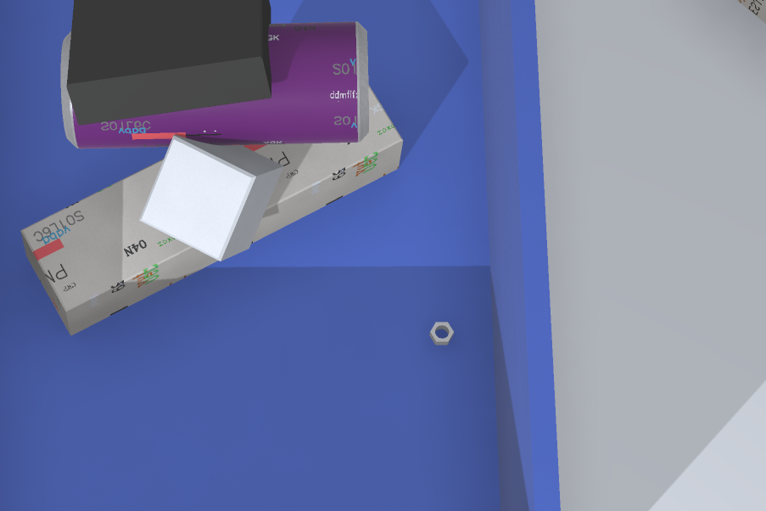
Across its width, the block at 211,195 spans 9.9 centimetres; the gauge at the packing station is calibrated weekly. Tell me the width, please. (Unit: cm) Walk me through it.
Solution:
Physical span: about 9.9 cm (given)
No estimate is needed, so the answer is 9.9 cm.
